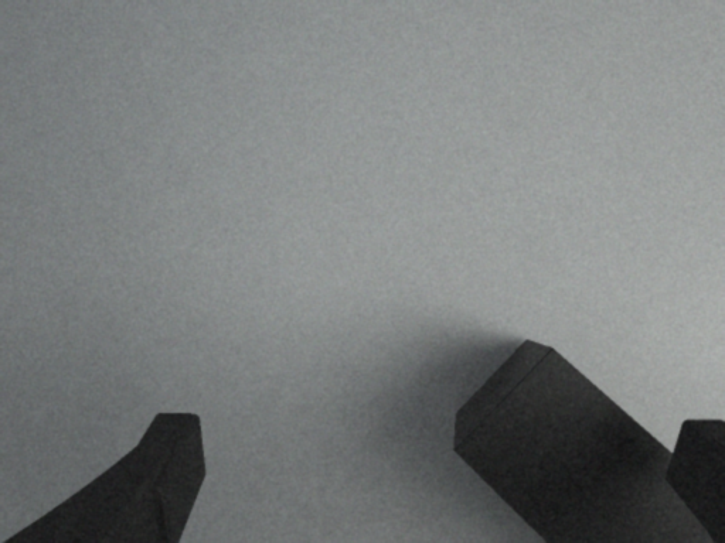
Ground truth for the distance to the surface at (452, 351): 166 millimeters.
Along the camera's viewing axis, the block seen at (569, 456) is 112 millimeters out.
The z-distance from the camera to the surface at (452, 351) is 166 millimeters.
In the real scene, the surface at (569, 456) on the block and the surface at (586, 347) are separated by 55 millimeters, point to point.
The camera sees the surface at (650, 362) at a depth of 153 millimeters.
